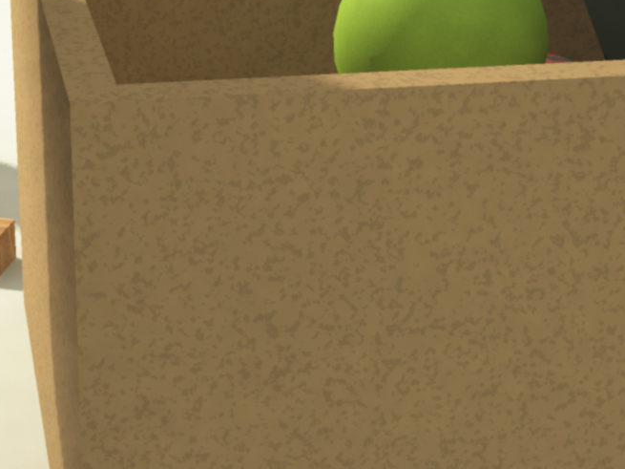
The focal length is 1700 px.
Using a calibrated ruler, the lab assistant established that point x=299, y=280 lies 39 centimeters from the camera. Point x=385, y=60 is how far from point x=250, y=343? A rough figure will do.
It comes to 14 centimeters.

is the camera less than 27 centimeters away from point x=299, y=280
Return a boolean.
False

